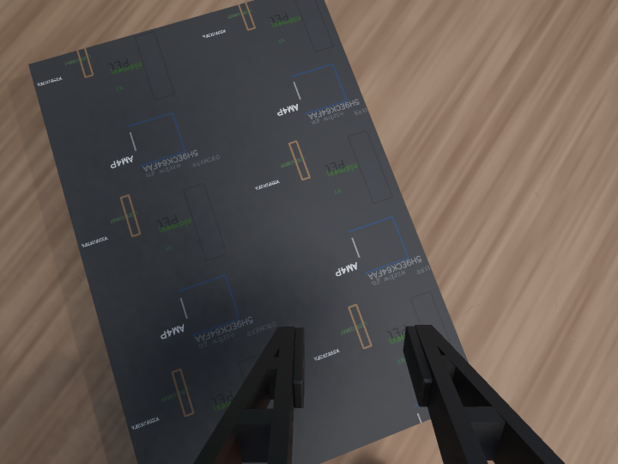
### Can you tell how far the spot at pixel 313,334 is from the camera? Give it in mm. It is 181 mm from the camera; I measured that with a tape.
181

